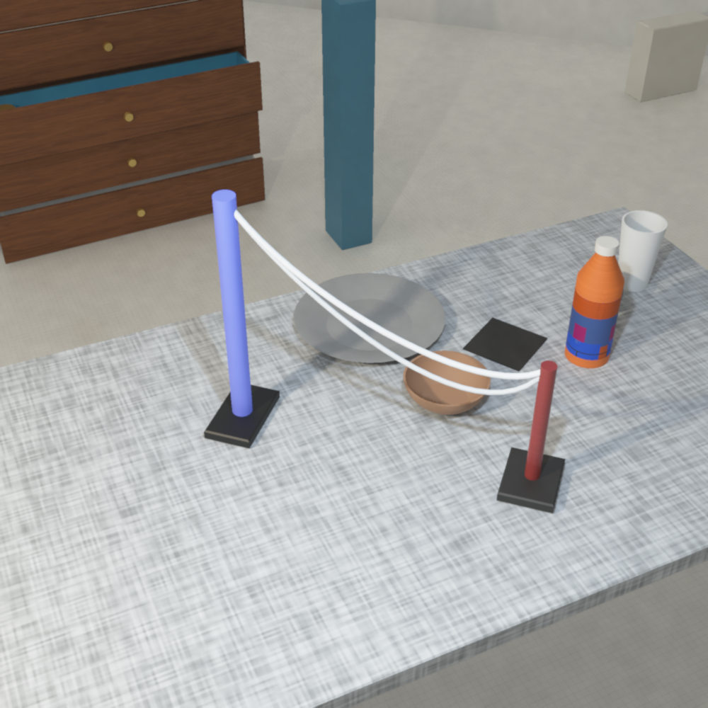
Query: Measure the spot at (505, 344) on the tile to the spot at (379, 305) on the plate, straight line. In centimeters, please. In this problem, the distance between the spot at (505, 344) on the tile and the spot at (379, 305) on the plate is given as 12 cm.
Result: 12
